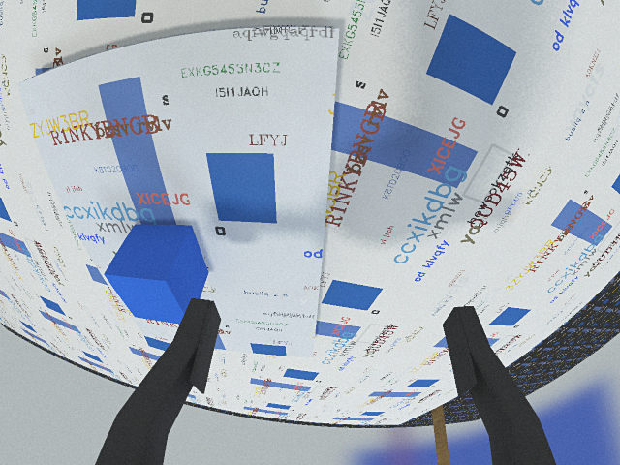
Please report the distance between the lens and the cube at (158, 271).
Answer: 4.5 inches
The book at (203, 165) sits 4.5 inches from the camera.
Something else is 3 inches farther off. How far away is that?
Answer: 7.5 inches
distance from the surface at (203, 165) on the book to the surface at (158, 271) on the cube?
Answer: 1.9 inches
